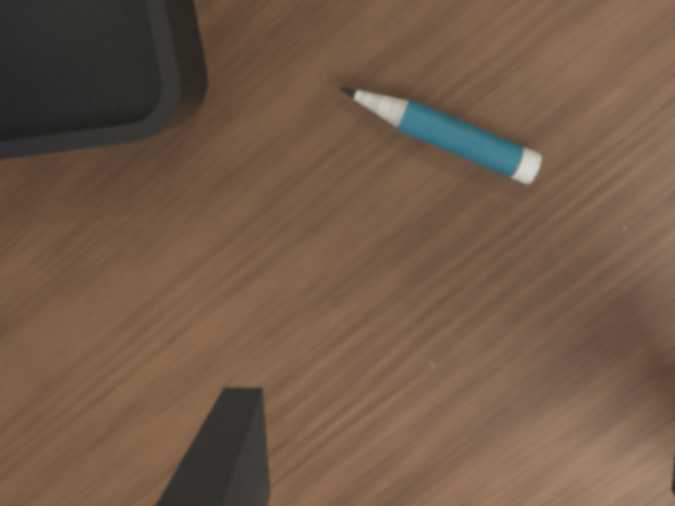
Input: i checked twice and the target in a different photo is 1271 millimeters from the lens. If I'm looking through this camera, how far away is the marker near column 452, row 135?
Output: 361 millimeters
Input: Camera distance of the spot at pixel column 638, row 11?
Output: 353 millimeters
